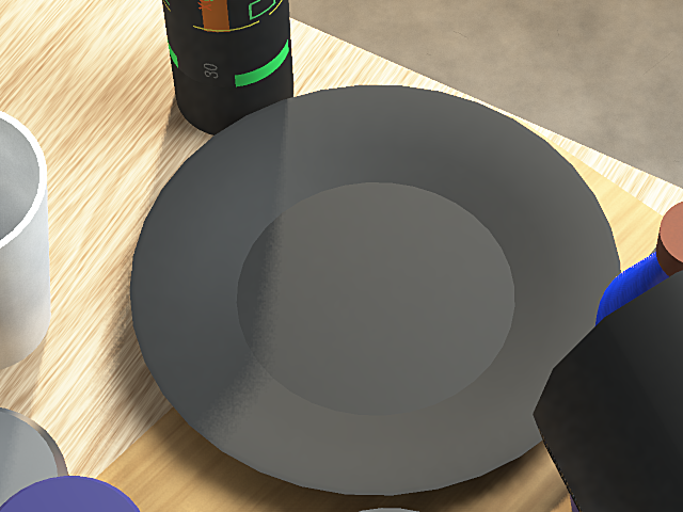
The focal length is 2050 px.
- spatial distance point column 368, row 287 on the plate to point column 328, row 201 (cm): 5.4
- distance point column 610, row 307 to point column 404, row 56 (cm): 139.7
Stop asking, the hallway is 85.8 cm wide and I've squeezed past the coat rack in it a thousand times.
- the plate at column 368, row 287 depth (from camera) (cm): 95.8
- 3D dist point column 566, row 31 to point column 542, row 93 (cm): 8.8
